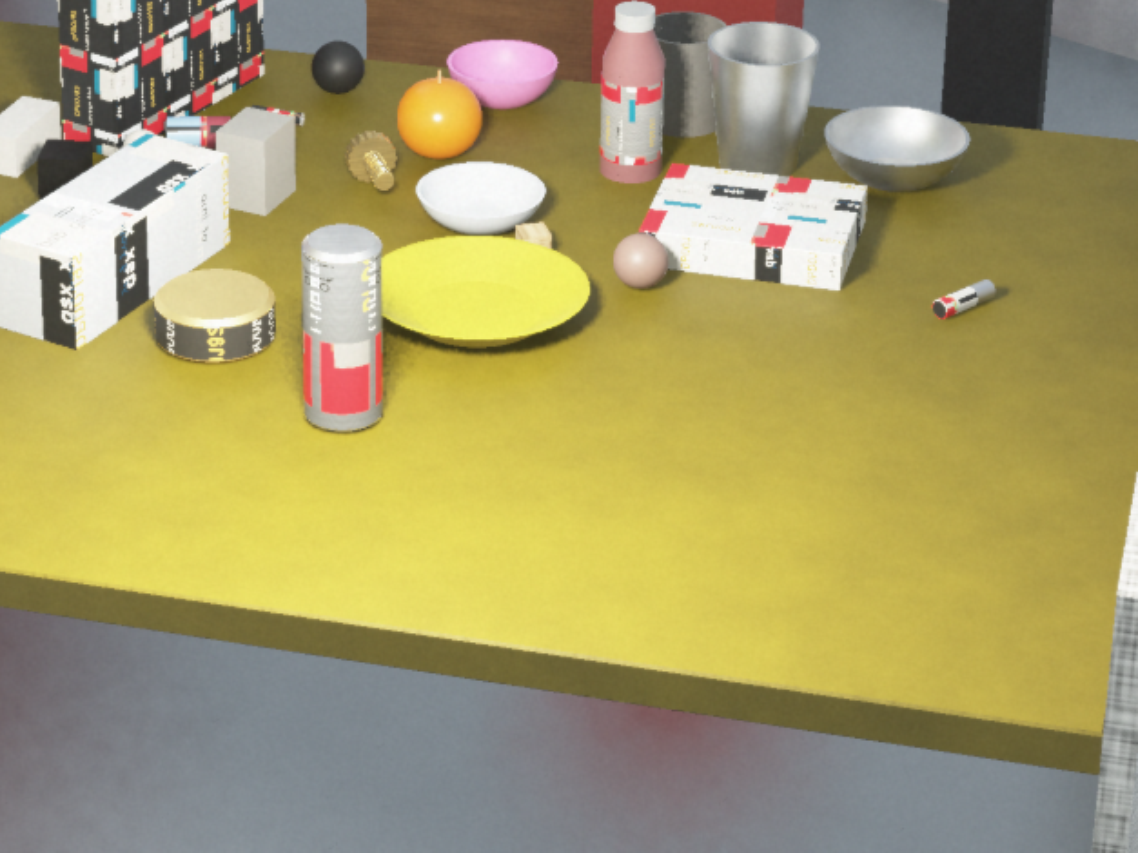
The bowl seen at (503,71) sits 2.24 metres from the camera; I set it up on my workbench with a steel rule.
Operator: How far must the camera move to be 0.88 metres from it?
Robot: 1.36 metres
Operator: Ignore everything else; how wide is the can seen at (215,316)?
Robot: 0.06 metres
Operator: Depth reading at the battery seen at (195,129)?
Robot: 2.16 metres
